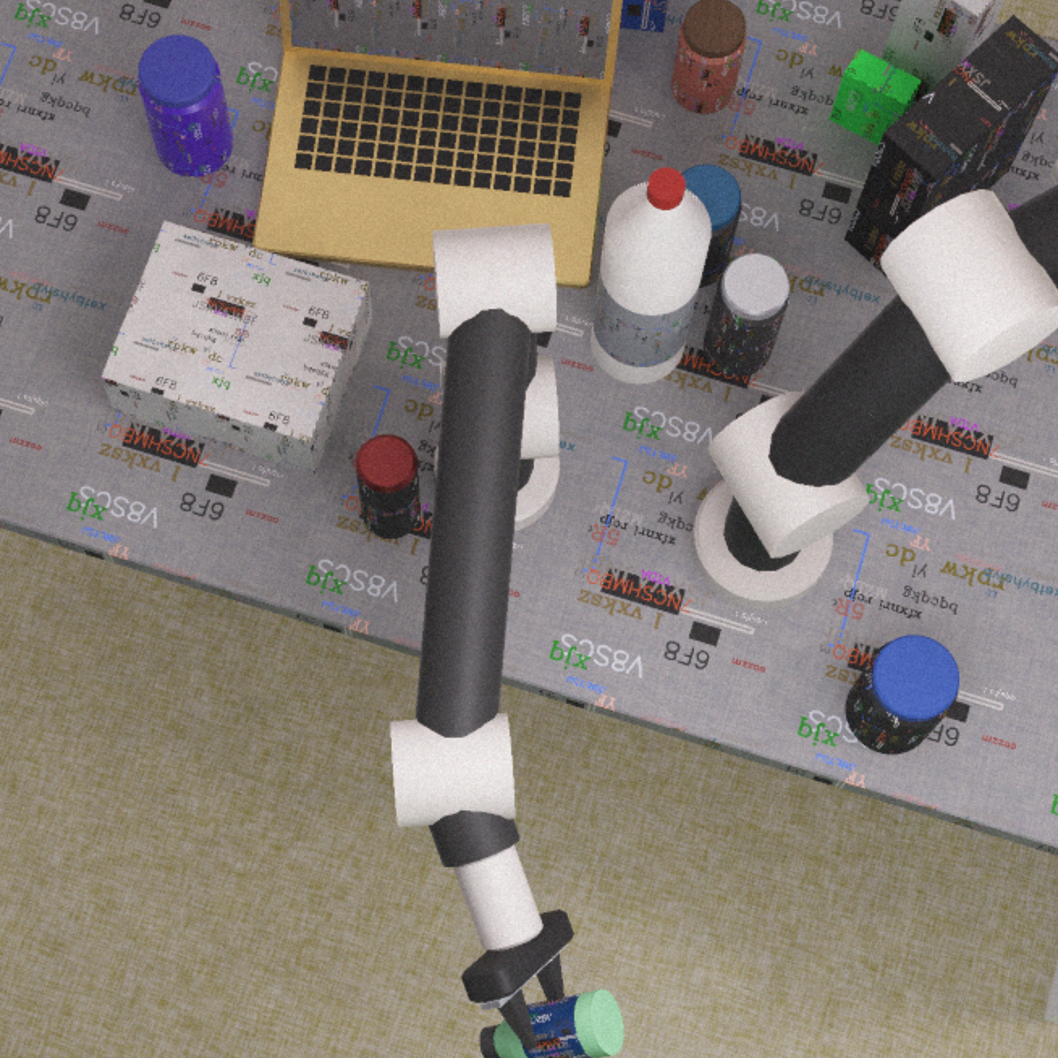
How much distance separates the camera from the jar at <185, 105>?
1.97 m
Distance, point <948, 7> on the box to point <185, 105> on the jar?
0.69 m
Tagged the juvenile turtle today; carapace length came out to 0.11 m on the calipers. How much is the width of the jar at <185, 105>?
0.07 m
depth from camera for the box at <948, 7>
1.96 m
